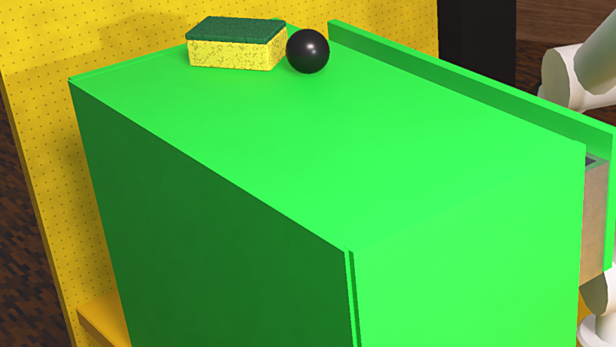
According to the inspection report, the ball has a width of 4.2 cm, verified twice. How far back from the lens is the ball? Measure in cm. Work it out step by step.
Real size = 4.2 cm (given)
Edges: (285, 51), (329, 51)
Apparent size = 329 - 285 = 44 px
Focal length: about 1030 px
Depth = focal length * real size / apparent size = 1030 * 4.2 / 44 = 98.3 cm
